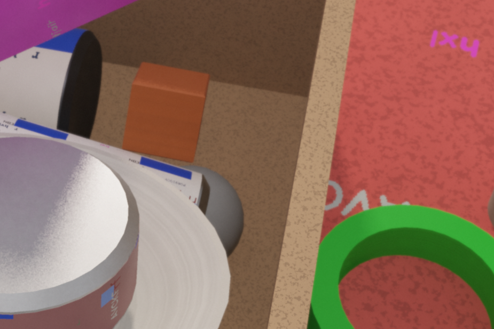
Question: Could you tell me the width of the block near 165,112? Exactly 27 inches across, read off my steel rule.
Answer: That 27 inches doesn't fit this picture. I'd estimate 1.2 inches.

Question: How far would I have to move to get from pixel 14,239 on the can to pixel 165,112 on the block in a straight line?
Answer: 4.9 inches

